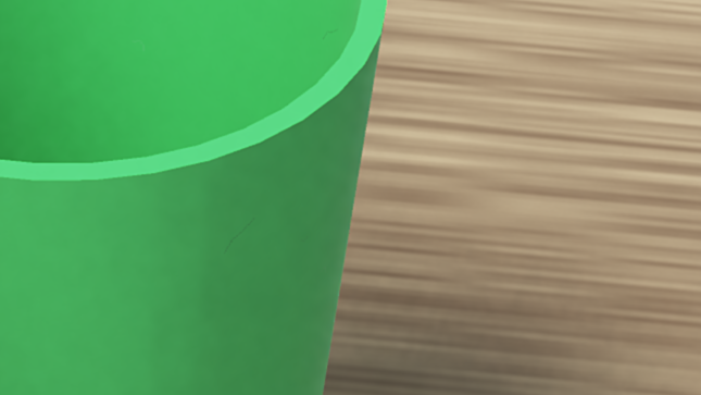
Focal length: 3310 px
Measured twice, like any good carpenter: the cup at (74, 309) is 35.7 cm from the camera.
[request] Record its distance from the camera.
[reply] 35.7 cm
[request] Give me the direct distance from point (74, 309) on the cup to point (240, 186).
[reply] about 2.3 cm
